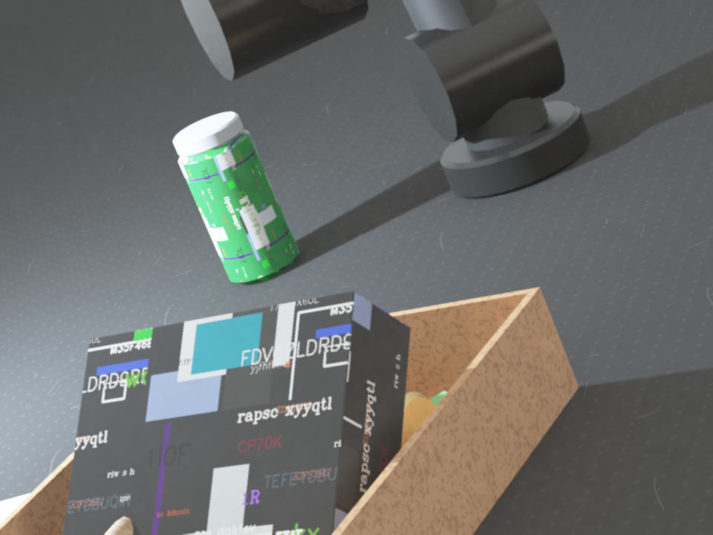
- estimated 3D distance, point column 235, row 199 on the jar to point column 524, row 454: 0.58 m.
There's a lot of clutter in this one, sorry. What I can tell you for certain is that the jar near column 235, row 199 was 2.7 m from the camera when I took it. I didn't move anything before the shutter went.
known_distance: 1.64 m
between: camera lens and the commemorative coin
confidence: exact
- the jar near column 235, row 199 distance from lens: 2.7 m.
